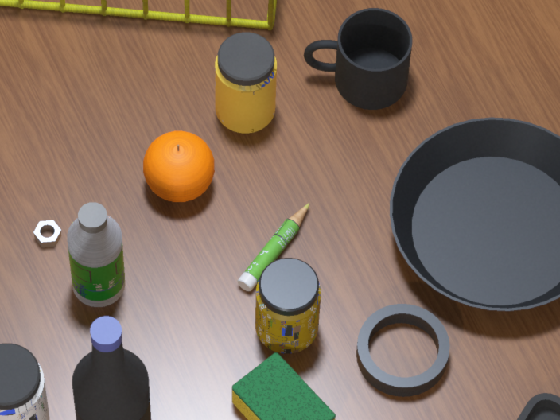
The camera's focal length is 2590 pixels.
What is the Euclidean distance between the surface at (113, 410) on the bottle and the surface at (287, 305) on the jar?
Looks like 0.25 metres.
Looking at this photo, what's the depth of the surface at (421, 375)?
Its depth is about 2.75 metres.
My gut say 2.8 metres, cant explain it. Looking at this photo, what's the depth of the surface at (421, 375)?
I'd estimate 2.75 metres.
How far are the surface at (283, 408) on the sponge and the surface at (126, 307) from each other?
approx 0.22 metres
